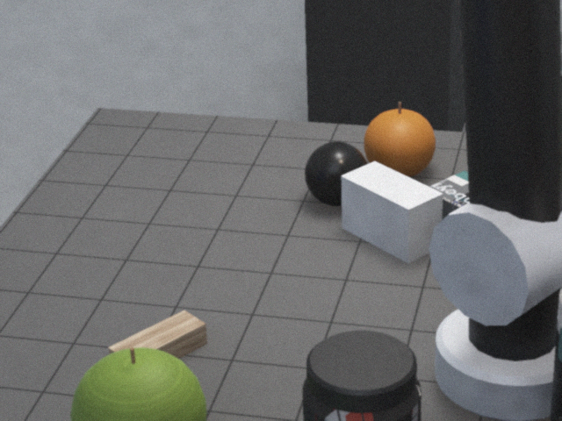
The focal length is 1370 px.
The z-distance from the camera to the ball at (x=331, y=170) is 109.9 centimetres.
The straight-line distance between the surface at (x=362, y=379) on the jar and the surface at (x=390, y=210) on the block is 33.6 centimetres.
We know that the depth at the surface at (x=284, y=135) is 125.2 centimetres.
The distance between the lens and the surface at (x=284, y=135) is 125.2 centimetres.
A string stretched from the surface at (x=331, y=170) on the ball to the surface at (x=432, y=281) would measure 13.5 centimetres.
